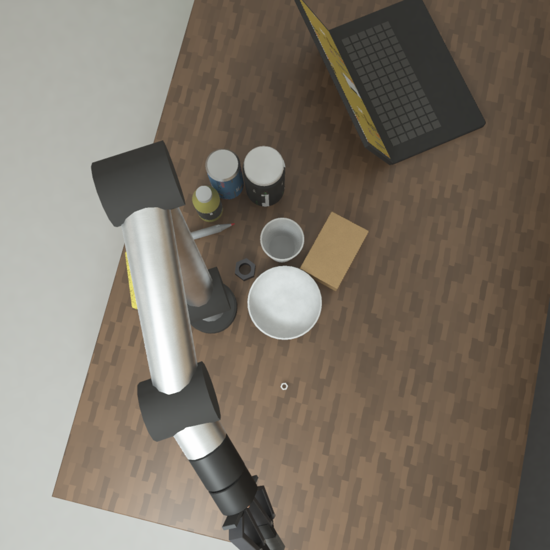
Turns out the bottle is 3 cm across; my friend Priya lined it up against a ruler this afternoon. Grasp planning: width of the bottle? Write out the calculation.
Physical span: about 3.0 cm (from the question)
Answer: 3.0 cm
